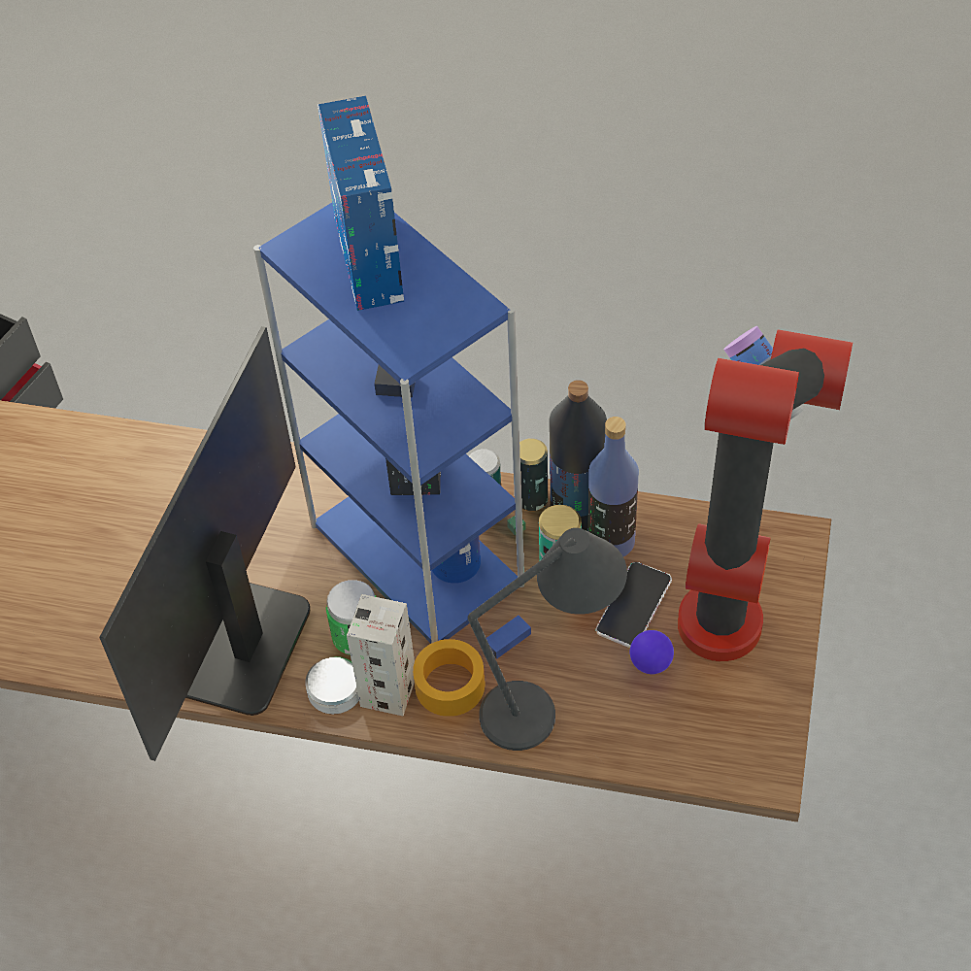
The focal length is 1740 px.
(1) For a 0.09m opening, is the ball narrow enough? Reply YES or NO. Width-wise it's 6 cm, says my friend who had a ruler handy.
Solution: YES
